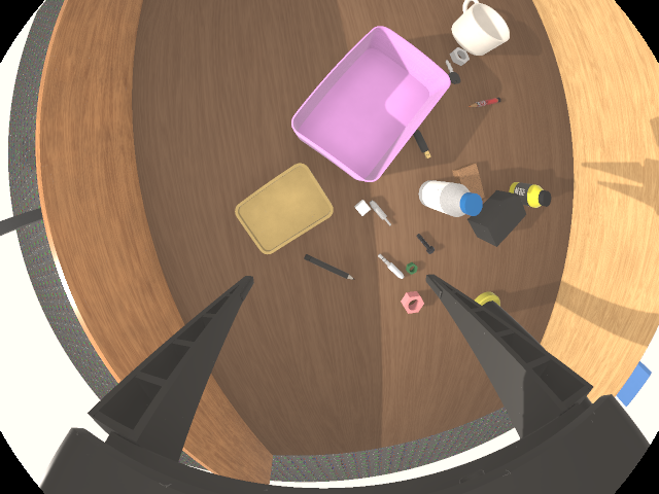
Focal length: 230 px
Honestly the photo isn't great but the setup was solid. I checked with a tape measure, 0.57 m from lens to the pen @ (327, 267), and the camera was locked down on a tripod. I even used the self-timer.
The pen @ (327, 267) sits 0.57 m from the camera.
